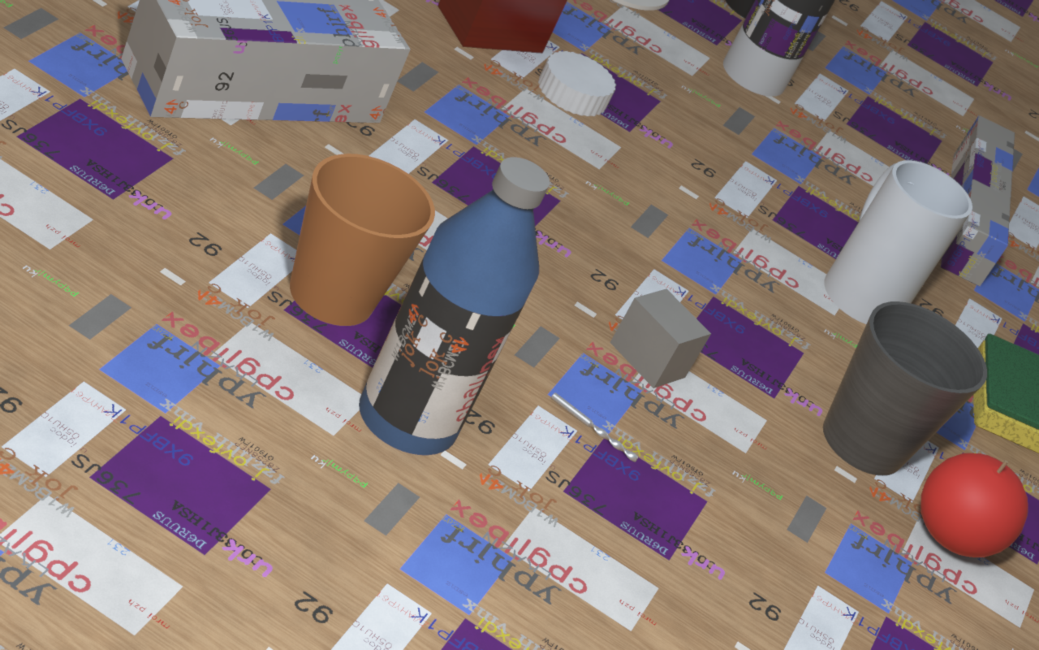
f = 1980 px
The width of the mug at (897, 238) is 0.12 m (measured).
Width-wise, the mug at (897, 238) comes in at 0.12 m.
